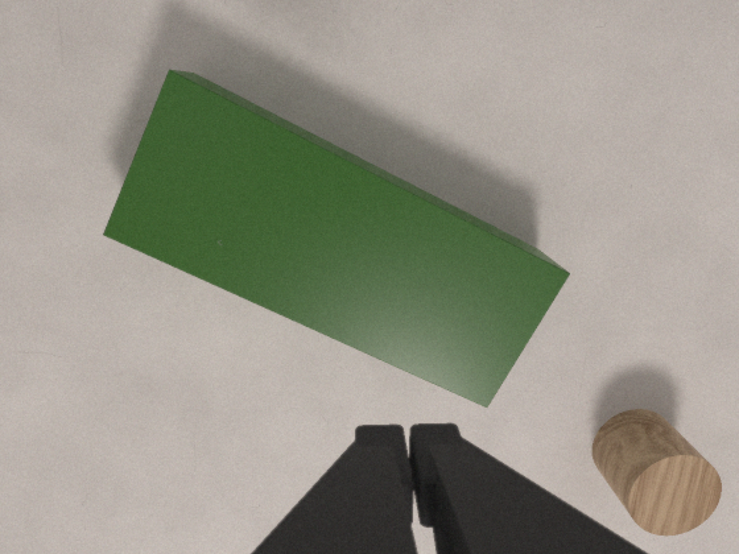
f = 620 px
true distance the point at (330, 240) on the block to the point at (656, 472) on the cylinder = 13.9 cm.
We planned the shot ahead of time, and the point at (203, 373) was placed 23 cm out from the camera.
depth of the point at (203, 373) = 23 cm.
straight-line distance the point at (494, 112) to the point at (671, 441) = 13.3 cm.
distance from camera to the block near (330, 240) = 18.5 cm.
